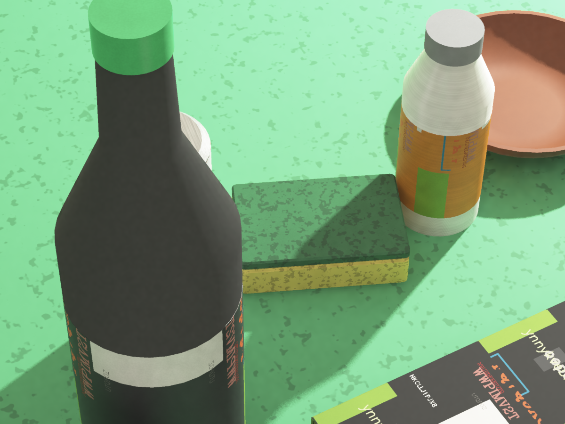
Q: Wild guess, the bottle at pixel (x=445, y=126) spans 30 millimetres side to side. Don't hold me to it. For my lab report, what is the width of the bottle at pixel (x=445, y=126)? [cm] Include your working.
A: Depth ≈ 86.4 cm
Opposite edges: (400, 116), (489, 128)
Apparent span = √((489 − 400)² + (128 − 116)²) = 90 px
Focal length ≈ 1630 px
Real span = depth × apparent span ÷ focal length = 86.4 × 90 ÷ 1630 = 4.8 cm
